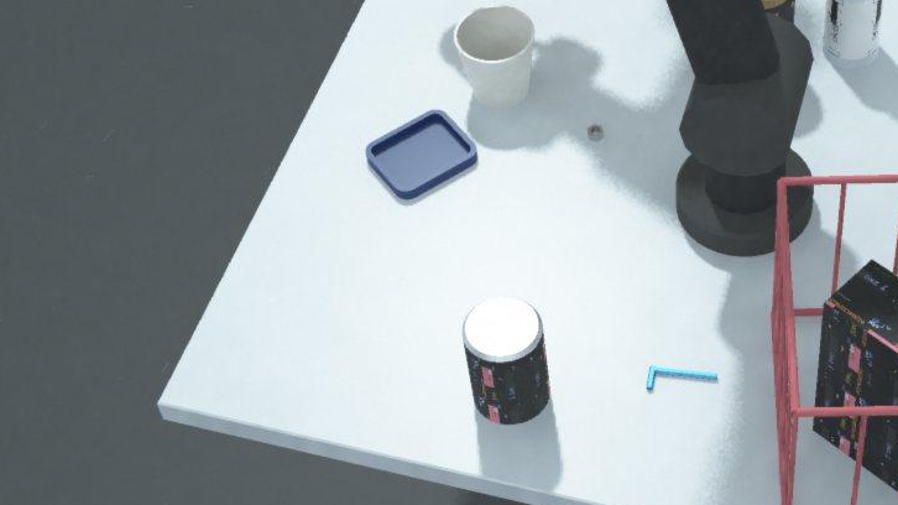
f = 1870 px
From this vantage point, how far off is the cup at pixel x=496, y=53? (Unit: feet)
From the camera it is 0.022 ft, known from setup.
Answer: 0.022 ft can't be right. It looks like about 6.6 ft.
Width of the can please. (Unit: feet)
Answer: 0.2 ft.
